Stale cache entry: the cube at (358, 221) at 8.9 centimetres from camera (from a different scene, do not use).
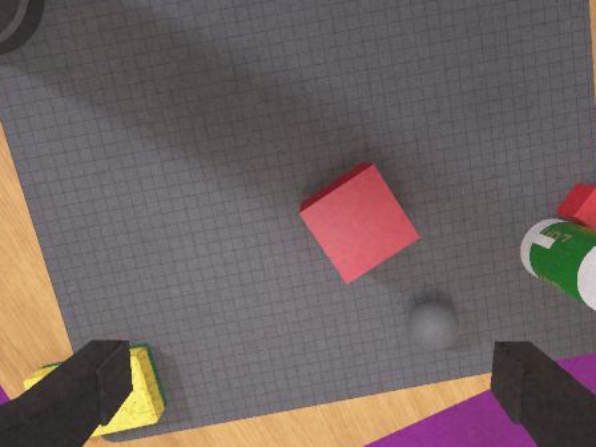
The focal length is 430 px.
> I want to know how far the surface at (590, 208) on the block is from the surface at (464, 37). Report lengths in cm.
15.6 centimetres
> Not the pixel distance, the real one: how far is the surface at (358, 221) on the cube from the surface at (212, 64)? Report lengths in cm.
16 centimetres
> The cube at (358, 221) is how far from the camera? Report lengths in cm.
28.1 centimetres
